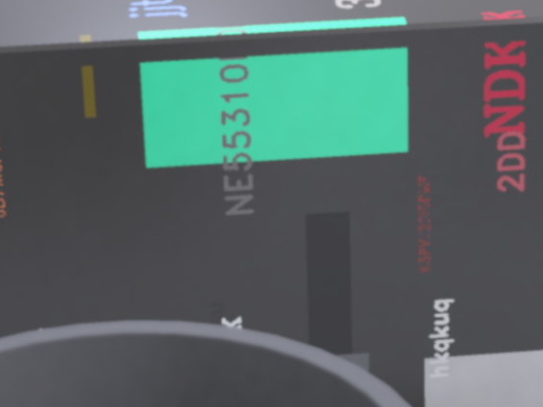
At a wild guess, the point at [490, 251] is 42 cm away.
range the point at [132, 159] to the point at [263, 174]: 2.3 cm.
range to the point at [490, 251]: 41 cm.
